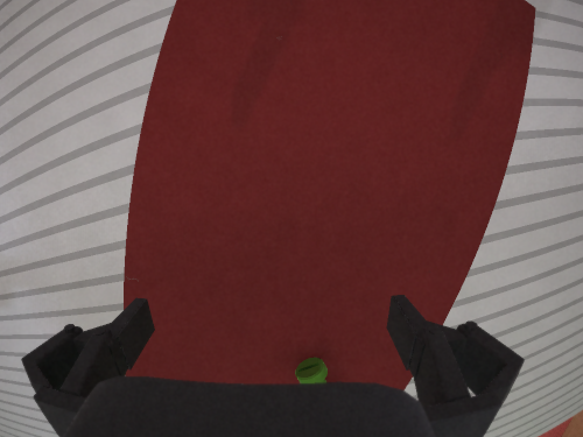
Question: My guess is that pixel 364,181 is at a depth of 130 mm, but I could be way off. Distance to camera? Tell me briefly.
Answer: Measured from the camera, pixel 364,181 is 153 mm away.

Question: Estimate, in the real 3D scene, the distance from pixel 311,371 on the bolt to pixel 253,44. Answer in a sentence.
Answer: A string stretched from pixel 311,371 on the bolt to pixel 253,44 would measure 181 mm.

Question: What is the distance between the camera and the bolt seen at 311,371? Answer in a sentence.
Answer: The bolt seen at 311,371 is at a depth of 167 mm.

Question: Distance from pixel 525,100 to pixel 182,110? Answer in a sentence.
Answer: In the real scene, pixel 182,110 and pixel 525,100 are separated by 194 mm, point to point.

